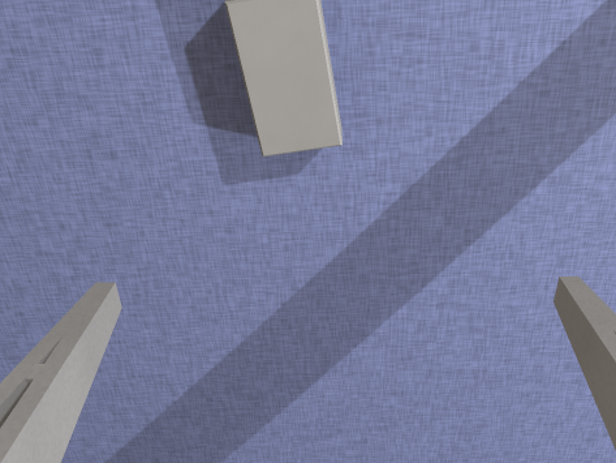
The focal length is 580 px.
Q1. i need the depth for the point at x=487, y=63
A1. In camera coordinates, the point at x=487, y=63 has a depth of 0.396 m.

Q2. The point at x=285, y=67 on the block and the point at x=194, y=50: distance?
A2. Going straight from the point at x=285, y=67 on the block to the point at x=194, y=50 covers 0.072 m.

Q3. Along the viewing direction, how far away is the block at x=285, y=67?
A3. The range from the camera to the block at x=285, y=67 is 0.372 m.

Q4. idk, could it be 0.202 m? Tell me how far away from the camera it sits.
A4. Measured from the camera, the block at x=285, y=67 is 0.372 m away.

